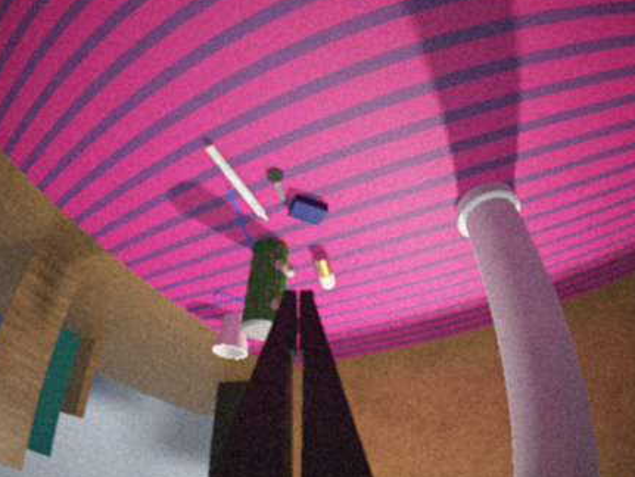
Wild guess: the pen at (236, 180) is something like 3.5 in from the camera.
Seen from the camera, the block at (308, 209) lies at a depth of 15.4 in.
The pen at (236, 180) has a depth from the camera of 14.3 in.
